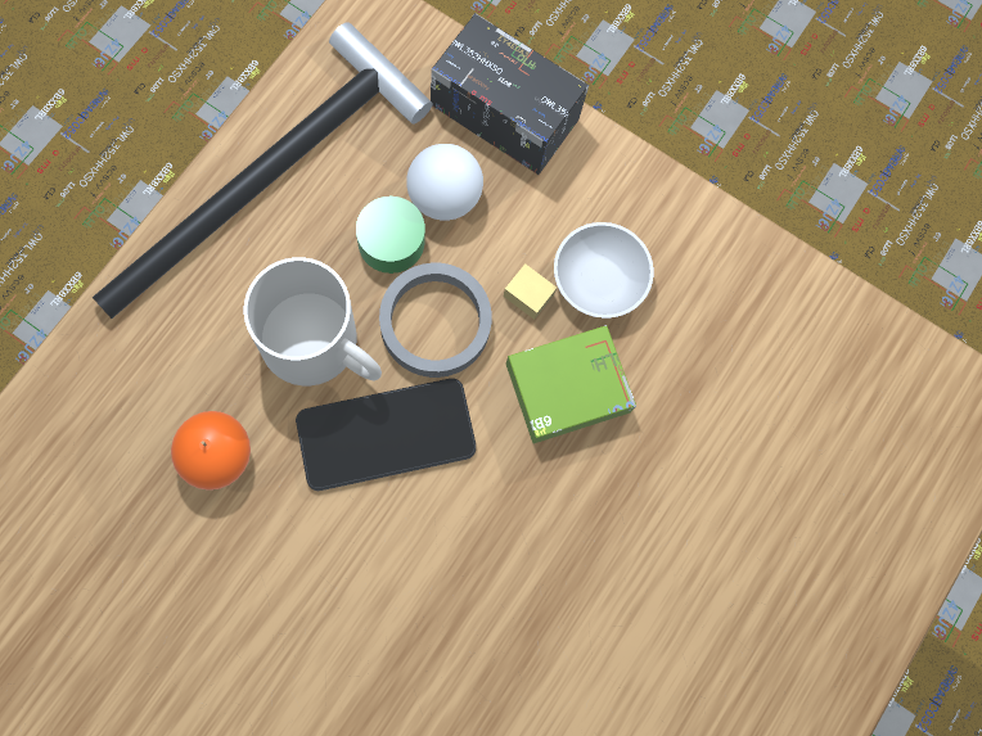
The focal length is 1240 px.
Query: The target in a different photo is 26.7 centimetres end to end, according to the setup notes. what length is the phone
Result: It comes to about 14.2 centimetres.
